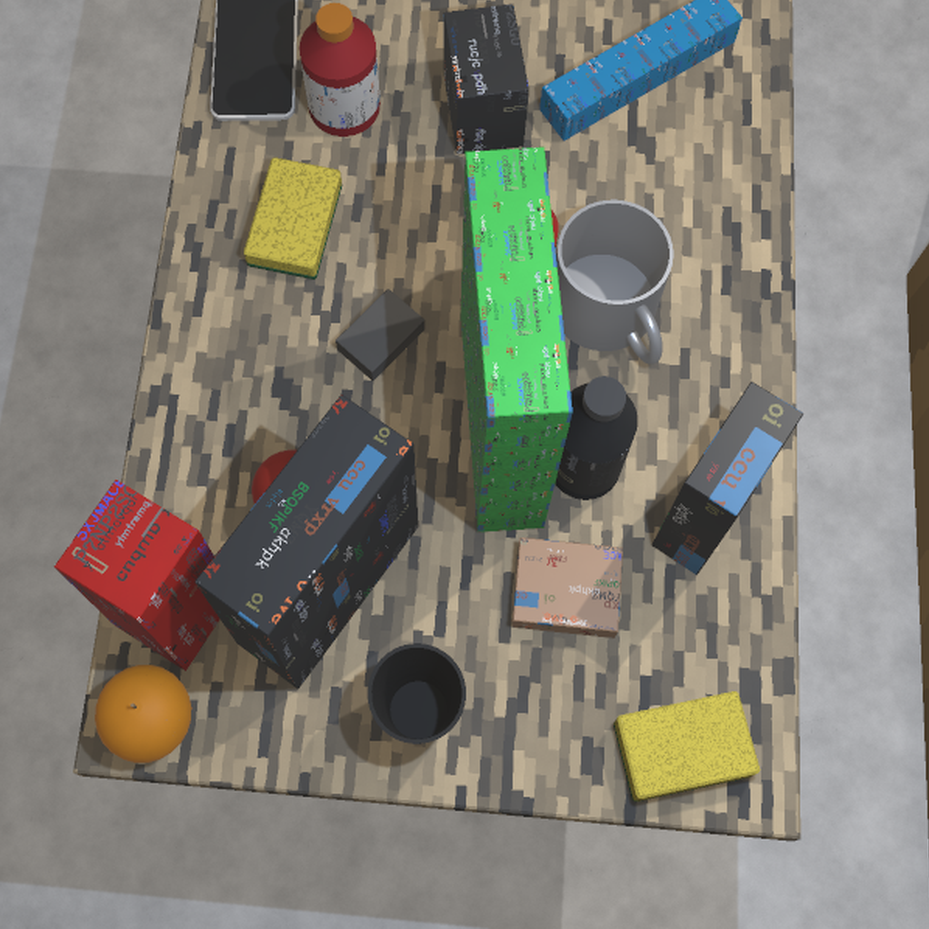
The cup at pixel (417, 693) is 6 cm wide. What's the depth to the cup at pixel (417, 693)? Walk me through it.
Physical span ≈ 6.0 cm (your figure)
Edge pixels: (368, 693), (465, 693)
Apparent span = 465 - 368 = 97 px
Focal length ≈ 1500 px
Distance from the camera = focal length × physical span / apparent span = 1500 × 6.0 / 97 = 92.8 cm
